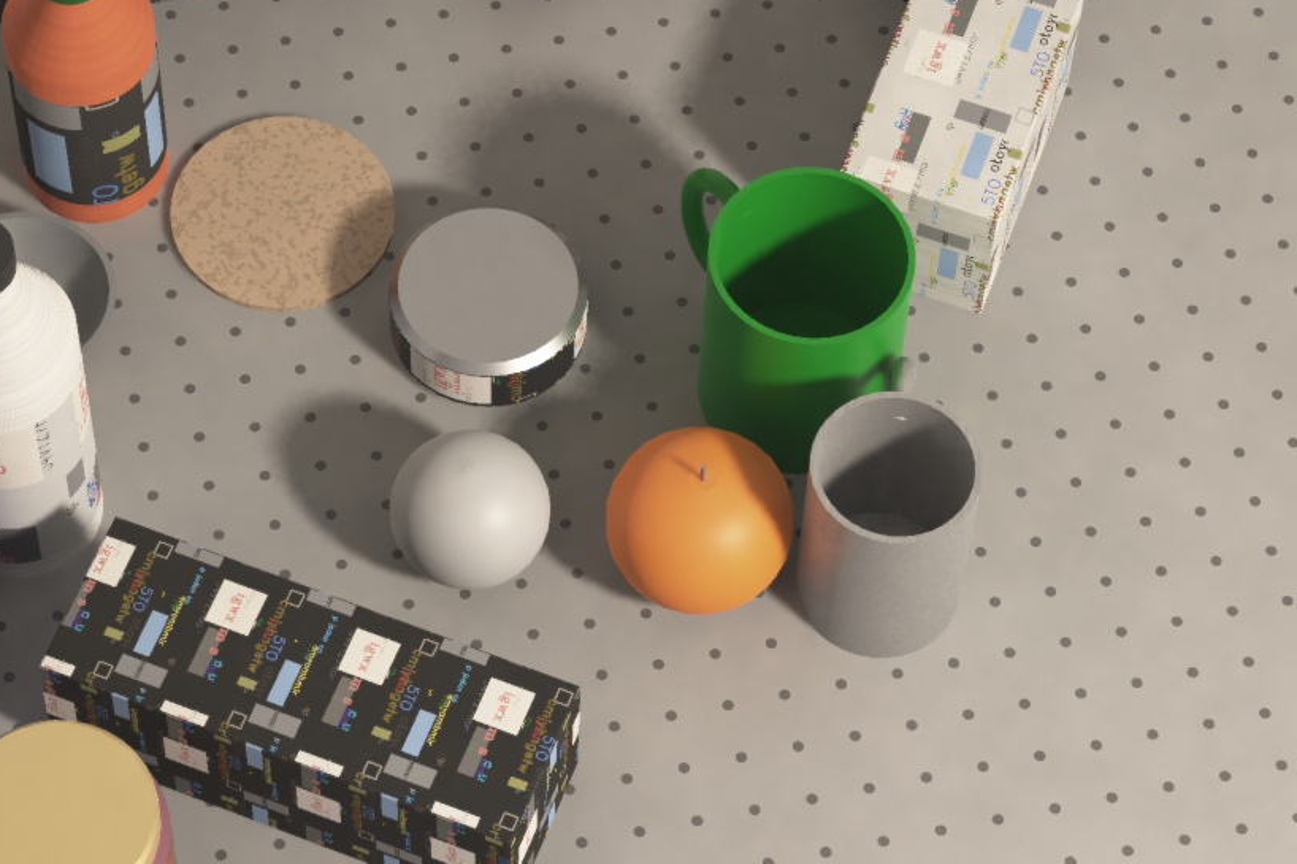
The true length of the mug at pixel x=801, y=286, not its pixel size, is 0.13 metres.
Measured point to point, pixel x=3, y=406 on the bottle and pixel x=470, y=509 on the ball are 0.2 metres apart.
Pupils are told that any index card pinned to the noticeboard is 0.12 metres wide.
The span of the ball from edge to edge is 0.07 metres.
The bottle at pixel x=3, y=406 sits 1.81 metres from the camera.
